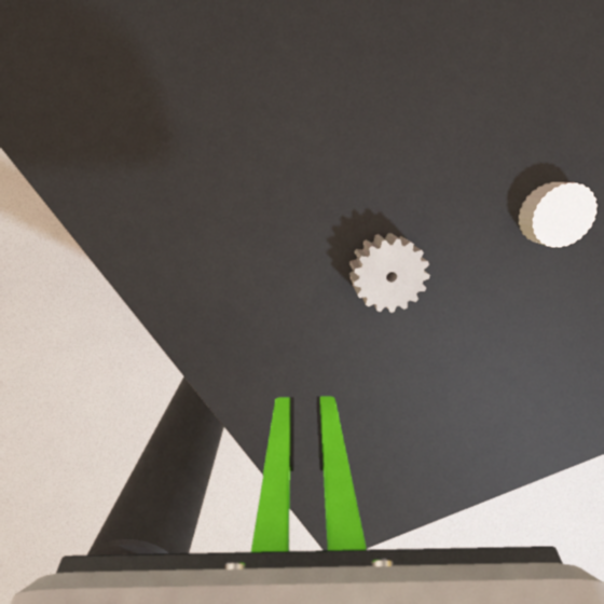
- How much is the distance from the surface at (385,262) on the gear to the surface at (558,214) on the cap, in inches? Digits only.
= 4.4
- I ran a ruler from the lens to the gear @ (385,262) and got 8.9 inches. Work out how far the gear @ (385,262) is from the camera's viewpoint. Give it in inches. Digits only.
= 8.9
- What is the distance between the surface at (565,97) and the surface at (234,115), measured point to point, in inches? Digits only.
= 7.9
